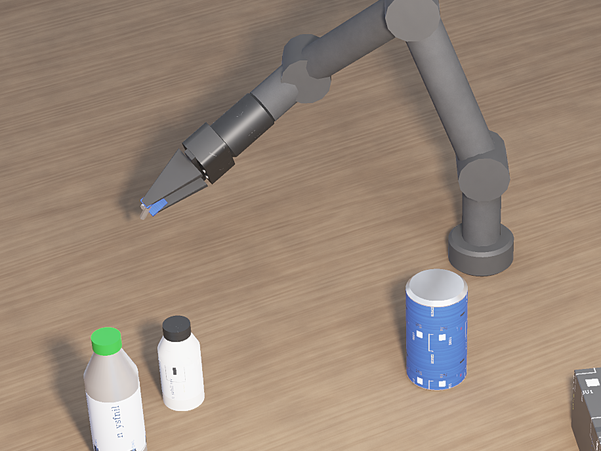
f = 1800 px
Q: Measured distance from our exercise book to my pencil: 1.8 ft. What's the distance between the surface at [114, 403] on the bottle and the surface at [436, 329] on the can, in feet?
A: About 1.1 ft.
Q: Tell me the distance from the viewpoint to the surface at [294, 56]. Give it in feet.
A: About 6.9 ft.
